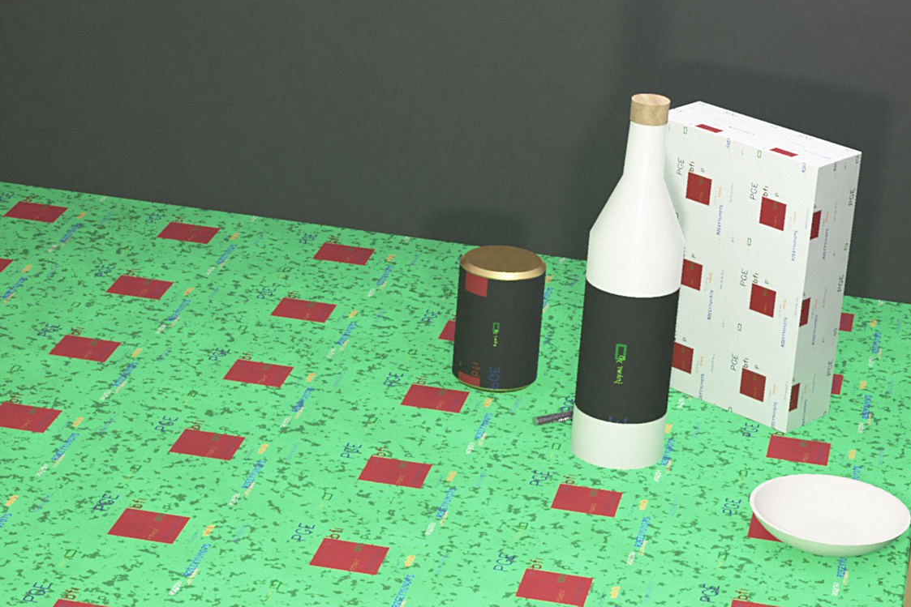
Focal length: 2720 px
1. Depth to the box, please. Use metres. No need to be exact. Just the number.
2.3
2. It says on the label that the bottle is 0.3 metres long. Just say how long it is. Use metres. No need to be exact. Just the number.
0.3
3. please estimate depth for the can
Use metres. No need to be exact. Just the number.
2.2
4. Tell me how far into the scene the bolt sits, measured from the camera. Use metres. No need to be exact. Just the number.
2.2
